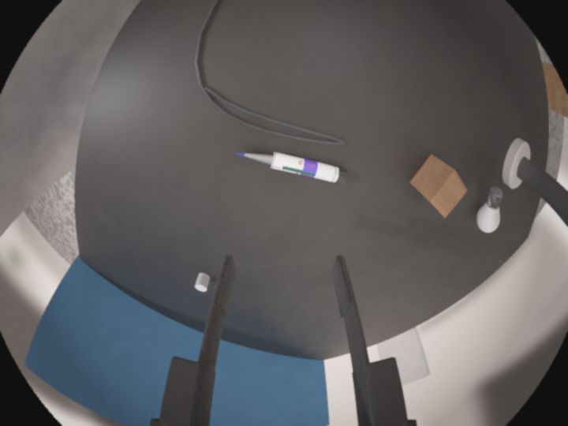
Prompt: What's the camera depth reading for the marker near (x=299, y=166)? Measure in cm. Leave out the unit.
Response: 15.9

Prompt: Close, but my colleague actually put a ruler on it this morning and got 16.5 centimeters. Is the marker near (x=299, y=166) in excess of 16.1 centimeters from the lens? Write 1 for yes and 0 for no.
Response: 1

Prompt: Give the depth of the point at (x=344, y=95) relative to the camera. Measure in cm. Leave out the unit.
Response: 14

